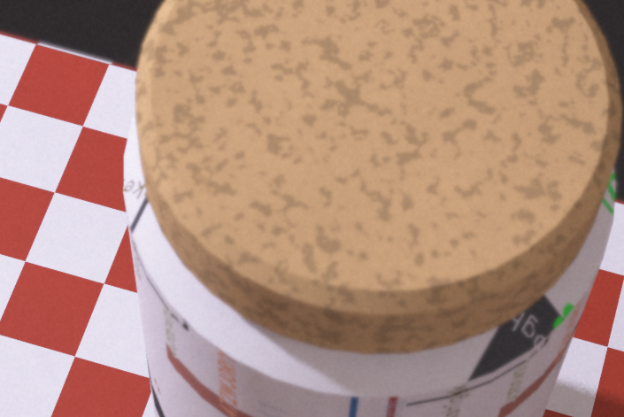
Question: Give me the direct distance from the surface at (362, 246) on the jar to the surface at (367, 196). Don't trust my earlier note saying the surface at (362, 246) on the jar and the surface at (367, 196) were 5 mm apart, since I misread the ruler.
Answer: Looks like 7 mm.

